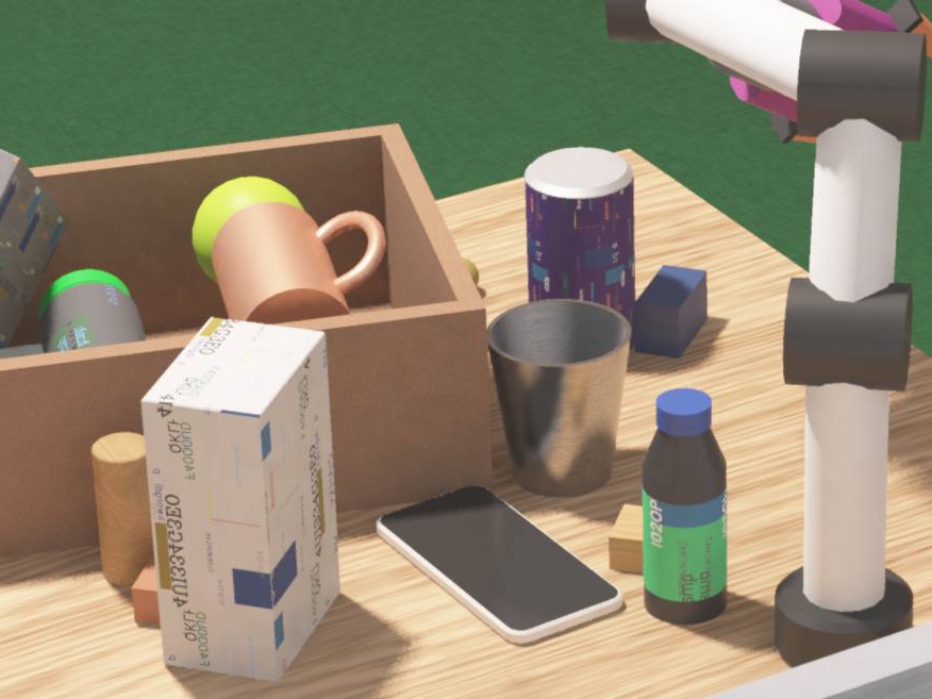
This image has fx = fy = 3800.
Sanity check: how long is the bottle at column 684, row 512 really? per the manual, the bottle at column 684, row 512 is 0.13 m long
The overall length of the bottle at column 684, row 512 works out to 0.13 m.
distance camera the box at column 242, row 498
The camera sees the box at column 242, row 498 at a depth of 1.96 m.
